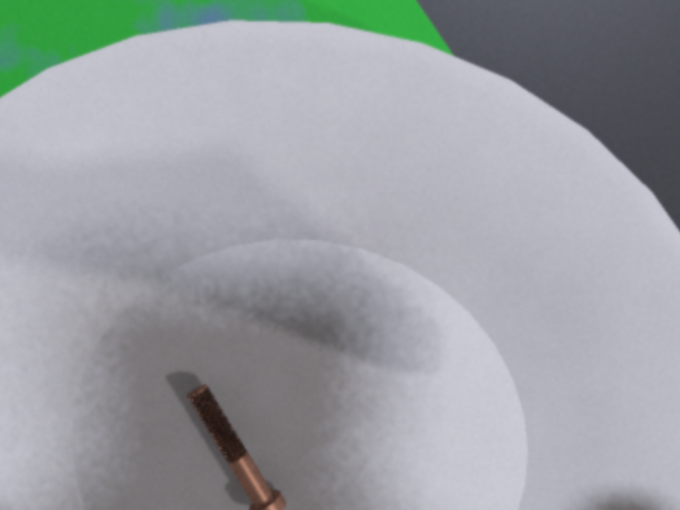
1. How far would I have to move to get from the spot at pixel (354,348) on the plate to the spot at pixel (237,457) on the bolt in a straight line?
Straight line: 27 mm.
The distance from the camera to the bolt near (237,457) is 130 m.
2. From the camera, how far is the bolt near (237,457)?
About 126 mm, going by the photo. Is 130 m a typo?
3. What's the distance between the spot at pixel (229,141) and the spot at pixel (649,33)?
I'd say 67 mm.
